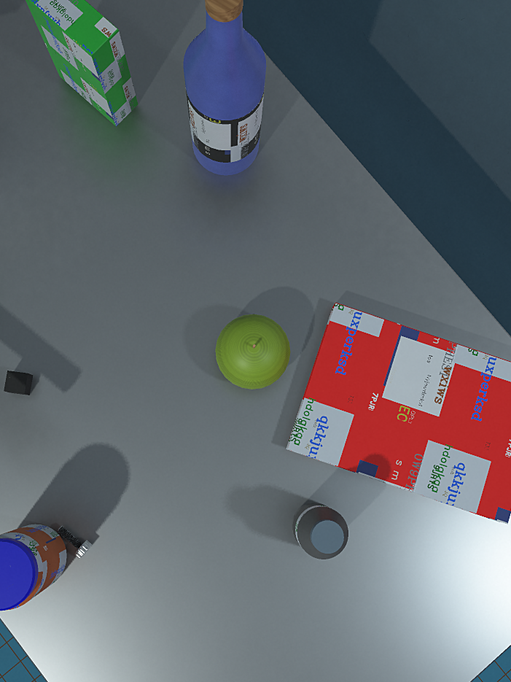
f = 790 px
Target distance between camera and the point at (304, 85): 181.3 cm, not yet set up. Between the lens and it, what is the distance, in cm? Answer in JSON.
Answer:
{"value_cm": 143.6}
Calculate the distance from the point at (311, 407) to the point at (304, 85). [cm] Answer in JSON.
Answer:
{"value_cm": 79.8}
